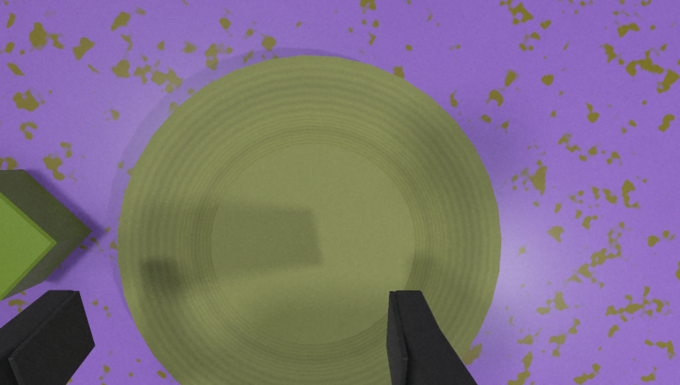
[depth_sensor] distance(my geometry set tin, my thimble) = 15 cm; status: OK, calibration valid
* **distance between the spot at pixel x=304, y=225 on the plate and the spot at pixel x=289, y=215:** 0.8 cm
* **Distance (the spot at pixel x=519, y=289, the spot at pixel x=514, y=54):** 11.1 cm
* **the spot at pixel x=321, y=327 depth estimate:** 18.7 cm
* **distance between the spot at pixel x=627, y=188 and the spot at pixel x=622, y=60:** 6 cm
